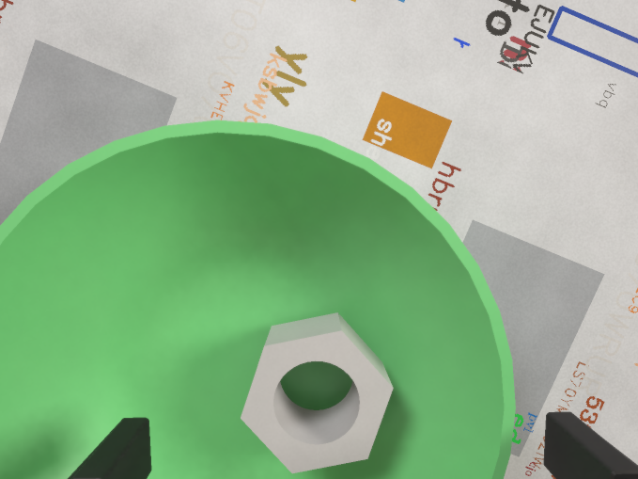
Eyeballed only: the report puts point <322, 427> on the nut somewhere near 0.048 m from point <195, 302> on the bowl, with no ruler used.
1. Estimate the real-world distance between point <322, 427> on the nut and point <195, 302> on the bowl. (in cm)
approximately 5.7 cm
